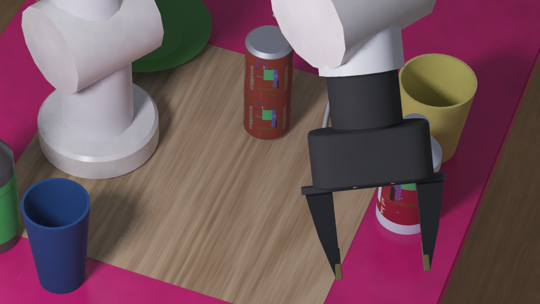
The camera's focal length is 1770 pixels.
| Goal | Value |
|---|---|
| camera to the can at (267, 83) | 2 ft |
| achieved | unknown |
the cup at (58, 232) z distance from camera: 6 ft
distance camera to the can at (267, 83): 6 ft
